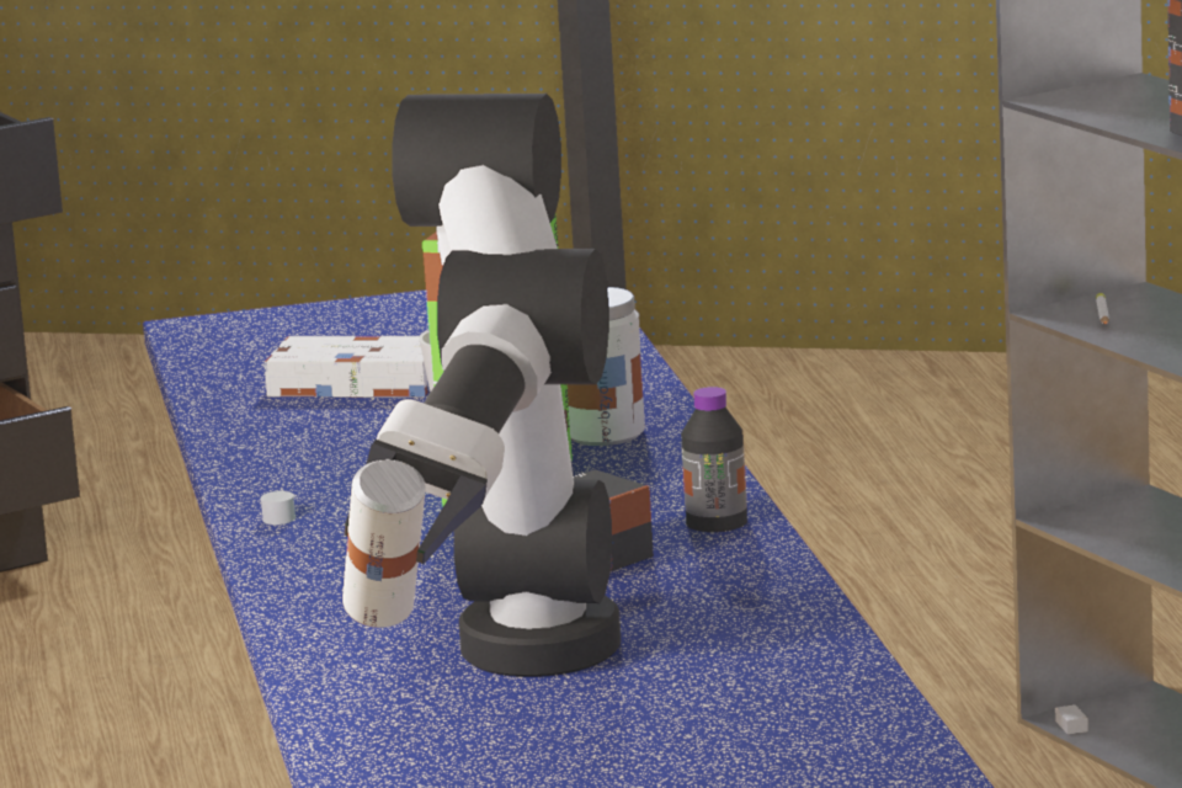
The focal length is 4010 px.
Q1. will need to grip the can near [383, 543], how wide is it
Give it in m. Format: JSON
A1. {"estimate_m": 0.05}

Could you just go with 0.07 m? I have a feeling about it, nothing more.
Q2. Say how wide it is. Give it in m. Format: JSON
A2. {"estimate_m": 0.05}

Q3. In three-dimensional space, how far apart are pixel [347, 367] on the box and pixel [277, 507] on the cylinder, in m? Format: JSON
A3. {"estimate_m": 0.4}

